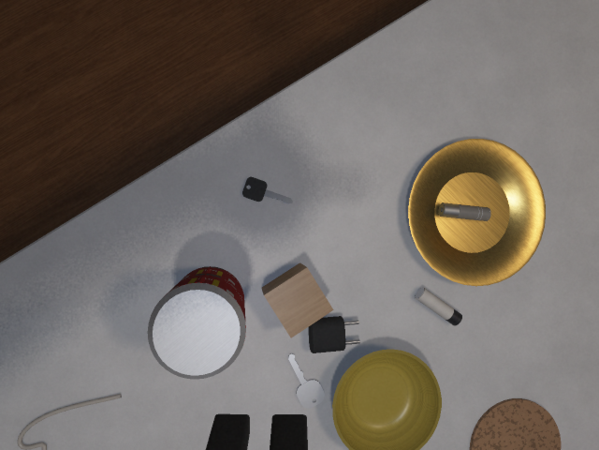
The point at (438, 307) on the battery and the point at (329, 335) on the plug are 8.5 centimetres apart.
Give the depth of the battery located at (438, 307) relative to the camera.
The camera is 31.6 centimetres from the battery located at (438, 307).

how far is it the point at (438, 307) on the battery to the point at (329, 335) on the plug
8.5 centimetres

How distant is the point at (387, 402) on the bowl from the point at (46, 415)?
Straight line: 23.9 centimetres.

